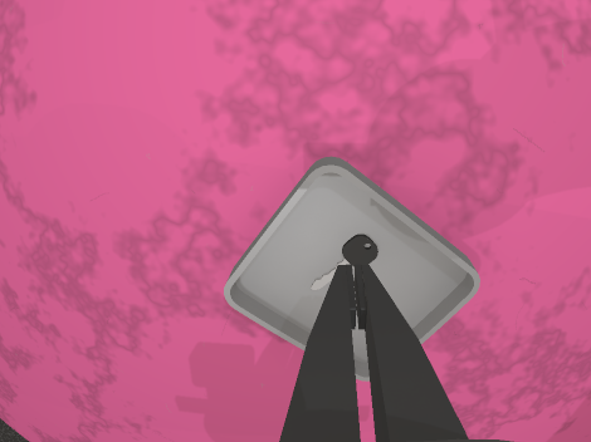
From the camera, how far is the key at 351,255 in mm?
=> 215 mm
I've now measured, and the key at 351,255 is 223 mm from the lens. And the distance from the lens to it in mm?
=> 223 mm
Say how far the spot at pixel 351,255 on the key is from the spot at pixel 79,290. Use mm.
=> 207 mm
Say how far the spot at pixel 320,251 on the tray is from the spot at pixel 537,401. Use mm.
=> 251 mm
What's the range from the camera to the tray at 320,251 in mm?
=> 227 mm
